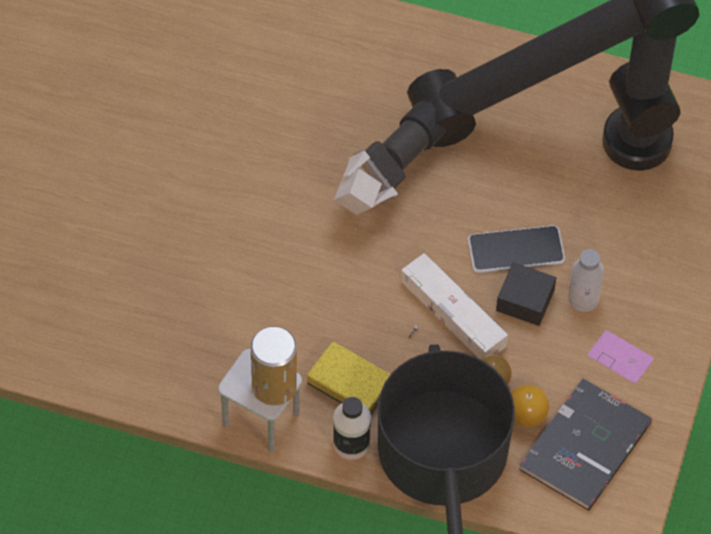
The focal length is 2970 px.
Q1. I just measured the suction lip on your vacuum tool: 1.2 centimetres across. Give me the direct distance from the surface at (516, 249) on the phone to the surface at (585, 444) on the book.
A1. I get 36 centimetres.

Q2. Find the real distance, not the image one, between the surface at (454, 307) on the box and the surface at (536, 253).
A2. Close to 18 centimetres.

